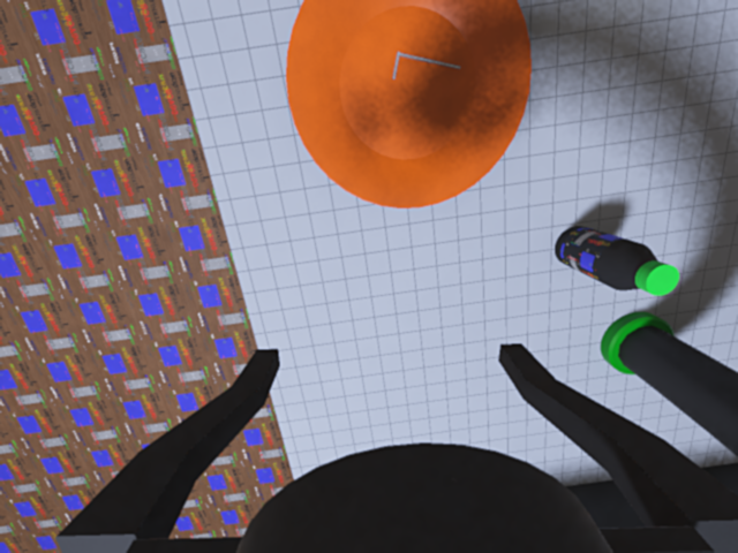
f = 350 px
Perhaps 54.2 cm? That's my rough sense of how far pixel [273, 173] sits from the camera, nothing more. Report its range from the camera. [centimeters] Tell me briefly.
Pixel [273, 173] sits 40.2 cm from the camera.
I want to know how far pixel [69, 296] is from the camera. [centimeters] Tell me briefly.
The camera is separated from pixel [69, 296] by 113.8 cm.
